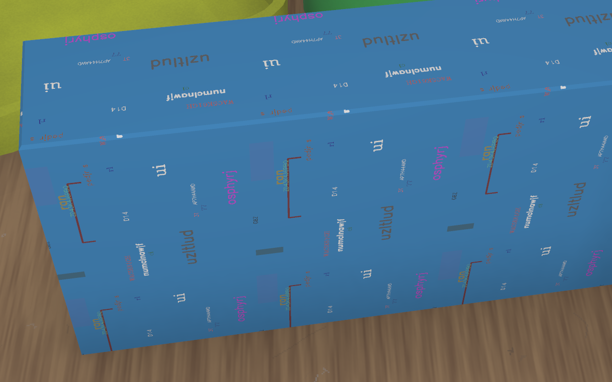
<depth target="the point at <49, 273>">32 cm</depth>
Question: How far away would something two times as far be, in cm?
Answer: 64

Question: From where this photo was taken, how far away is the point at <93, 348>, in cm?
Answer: 29.8

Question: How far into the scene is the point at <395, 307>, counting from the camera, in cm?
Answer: 30.7

